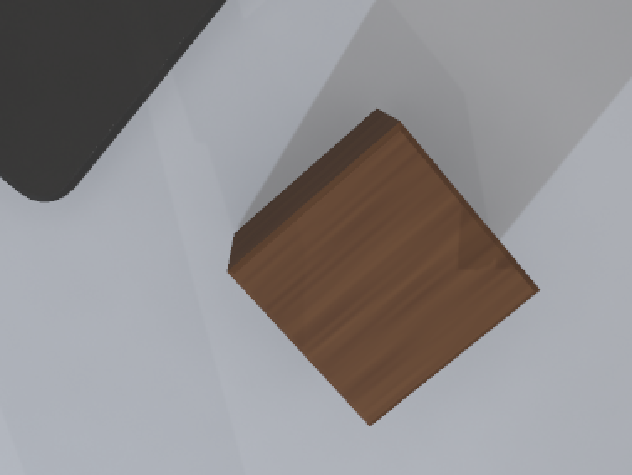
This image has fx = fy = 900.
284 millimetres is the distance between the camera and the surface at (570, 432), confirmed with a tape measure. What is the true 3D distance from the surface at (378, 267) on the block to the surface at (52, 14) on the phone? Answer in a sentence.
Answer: In the real scene, the surface at (378, 267) on the block and the surface at (52, 14) on the phone are separated by 111 millimetres, point to point.
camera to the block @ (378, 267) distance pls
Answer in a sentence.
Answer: Relative to the camera, the block @ (378, 267) sits at a depth of 219 millimetres.
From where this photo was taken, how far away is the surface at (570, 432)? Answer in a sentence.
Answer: Along the camera's viewing axis, the surface at (570, 432) is 284 millimetres out.
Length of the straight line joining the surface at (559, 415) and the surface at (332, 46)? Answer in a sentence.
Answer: A straight line from the surface at (559, 415) to the surface at (332, 46) would be 133 millimetres long.
